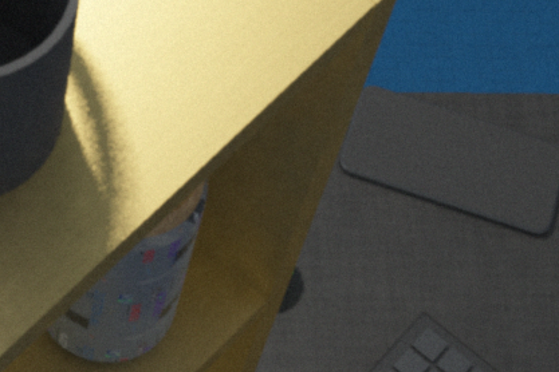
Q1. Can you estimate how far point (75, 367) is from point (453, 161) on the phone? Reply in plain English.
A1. About 46.3 cm, straight-line.

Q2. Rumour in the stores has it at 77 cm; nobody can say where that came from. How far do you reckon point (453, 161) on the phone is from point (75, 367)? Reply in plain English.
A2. About 46.3 cm, straight-line.

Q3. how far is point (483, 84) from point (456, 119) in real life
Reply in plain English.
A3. Approximately 112.6 cm.

